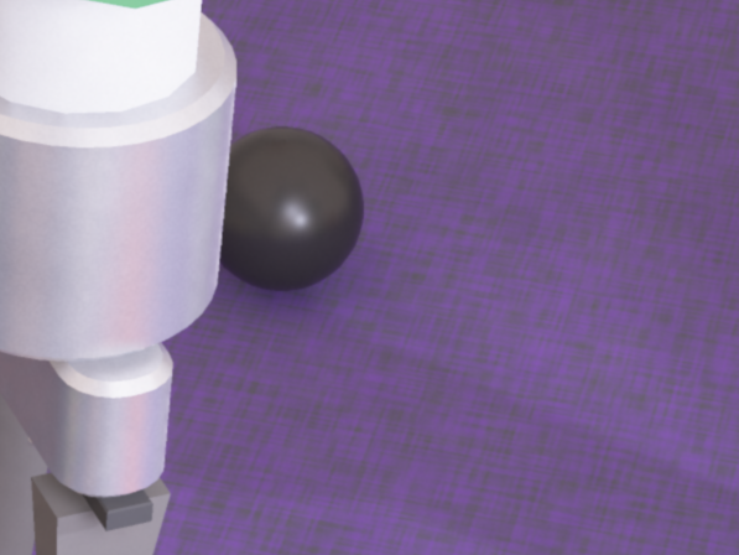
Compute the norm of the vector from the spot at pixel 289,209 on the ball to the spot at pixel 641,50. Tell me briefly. Looks like 215 mm.
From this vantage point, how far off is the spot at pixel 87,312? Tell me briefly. Estimated at 843 mm.
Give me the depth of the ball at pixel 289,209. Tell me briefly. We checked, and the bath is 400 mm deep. Its depth is about 1266 mm.
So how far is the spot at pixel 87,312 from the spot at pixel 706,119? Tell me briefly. 583 mm
